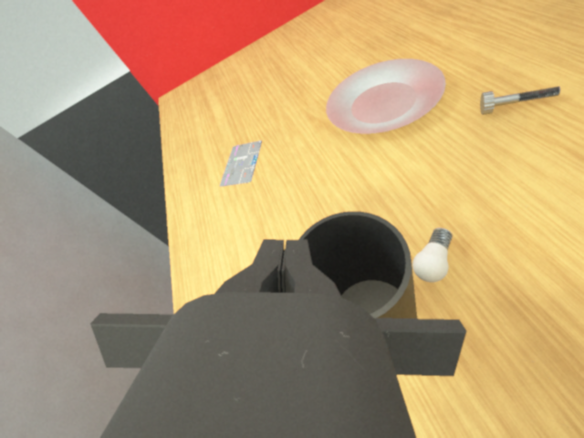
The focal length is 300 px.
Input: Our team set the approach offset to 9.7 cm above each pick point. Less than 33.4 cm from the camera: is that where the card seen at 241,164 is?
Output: No
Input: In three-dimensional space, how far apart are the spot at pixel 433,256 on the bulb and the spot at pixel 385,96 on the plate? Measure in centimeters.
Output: 26.5
